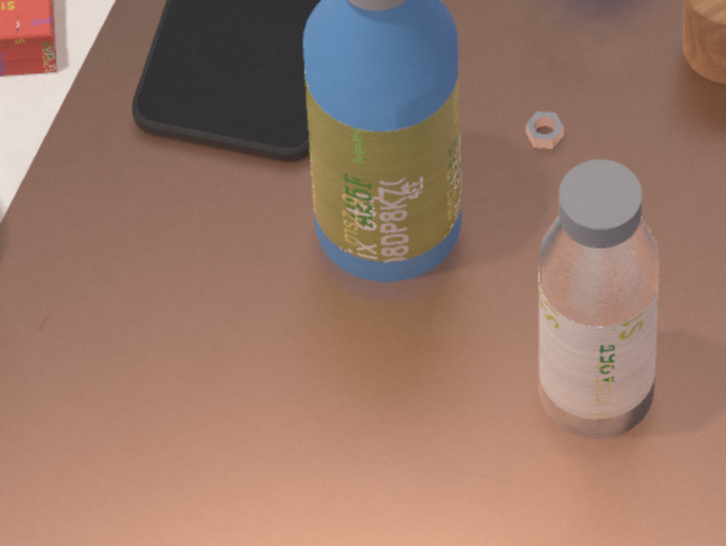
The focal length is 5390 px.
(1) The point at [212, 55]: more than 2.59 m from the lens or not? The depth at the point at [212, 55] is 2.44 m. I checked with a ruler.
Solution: no
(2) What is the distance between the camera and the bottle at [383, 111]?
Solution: around 2.27 m
